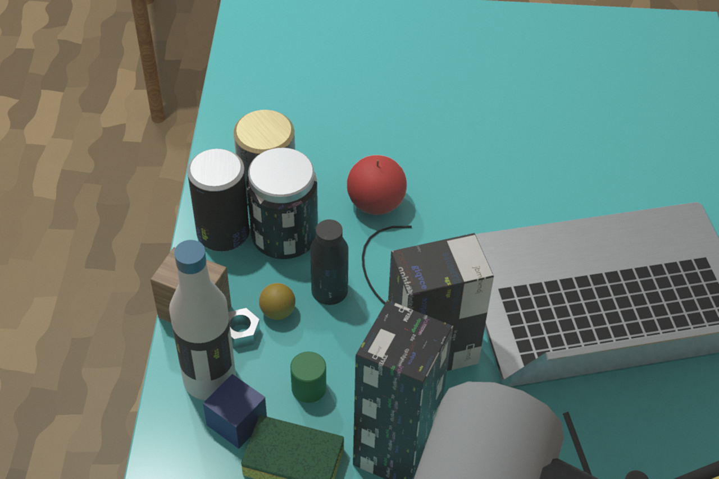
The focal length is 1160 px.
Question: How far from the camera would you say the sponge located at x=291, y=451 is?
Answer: Its depth is about 123.2 cm.

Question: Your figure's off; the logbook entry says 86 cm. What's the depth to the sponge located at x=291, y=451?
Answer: The depth is 86 cm.

